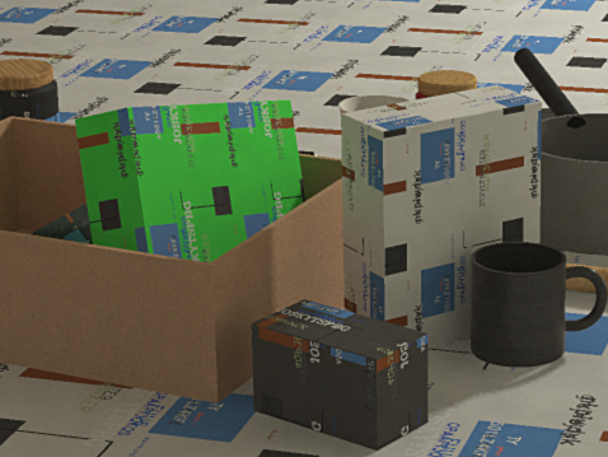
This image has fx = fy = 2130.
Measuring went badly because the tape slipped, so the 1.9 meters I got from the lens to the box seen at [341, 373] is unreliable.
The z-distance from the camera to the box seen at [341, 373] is 1.67 meters.
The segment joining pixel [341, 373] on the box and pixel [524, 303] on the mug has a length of 0.21 meters.
